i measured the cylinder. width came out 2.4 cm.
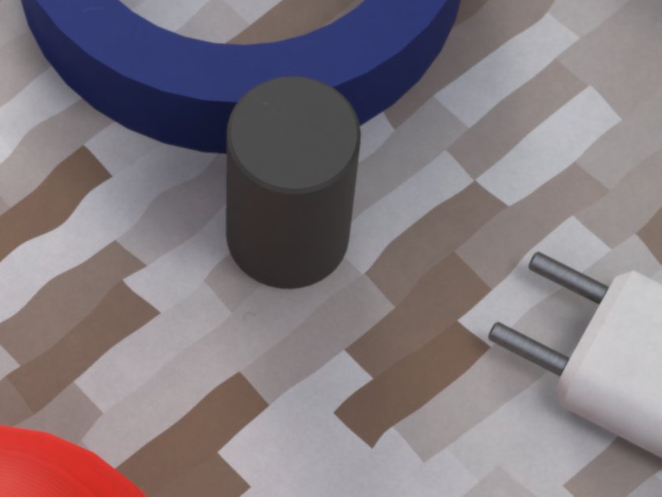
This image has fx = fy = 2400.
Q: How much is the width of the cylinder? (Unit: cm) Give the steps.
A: Physical size ~ 2.4 cm (as stated)
Answer: 2.4 cm
